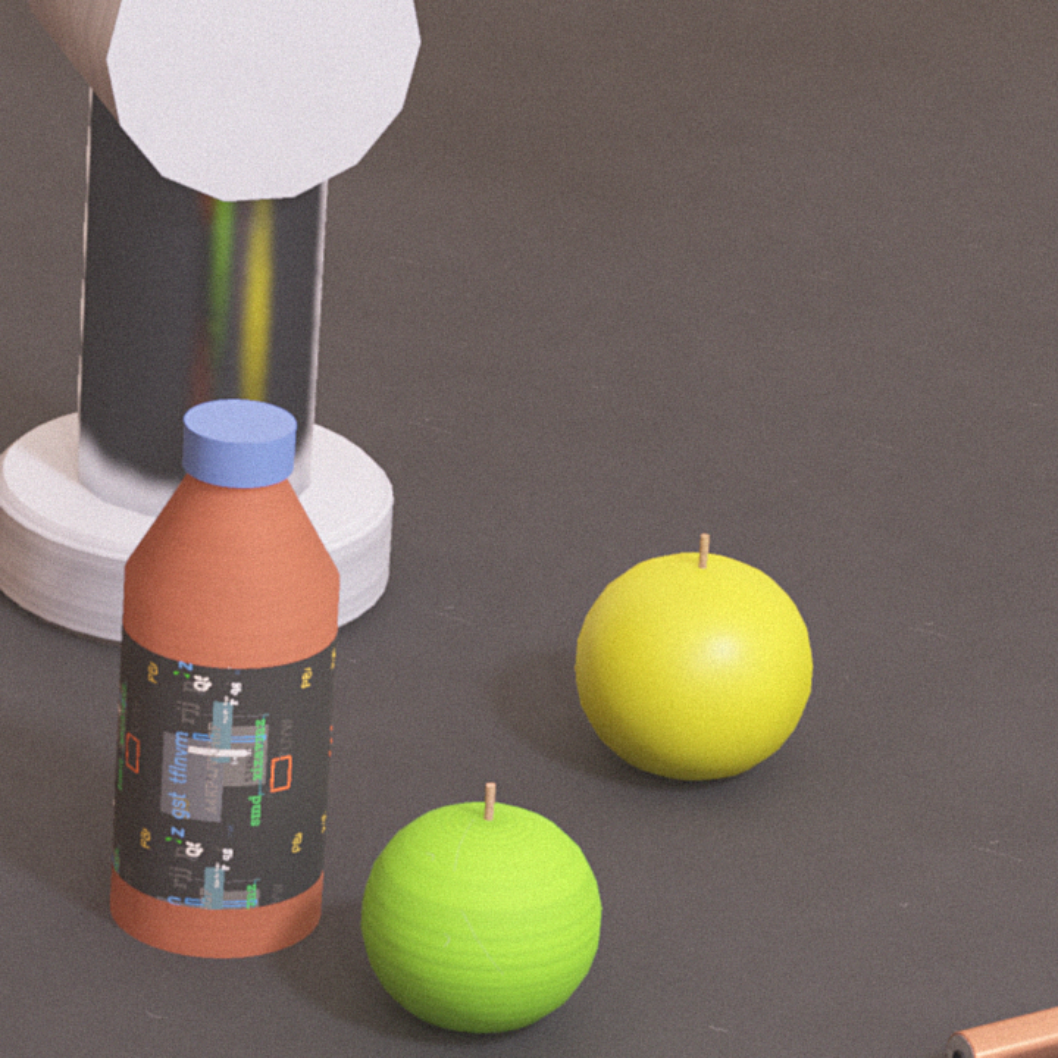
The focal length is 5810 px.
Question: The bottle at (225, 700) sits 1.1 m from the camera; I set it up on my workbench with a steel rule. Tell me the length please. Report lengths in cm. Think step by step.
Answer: Distance from the camera = 110.0 cm (your figure)
Endpoints: (214, 957), (240, 399)
Span in the image = √((240 − 214)² + (957 − 399)²) = 559 px
Actual span = distance from the camera × span in the image ÷ focal length = 110.0 × 559 ÷ 5810 = 10.6 cm
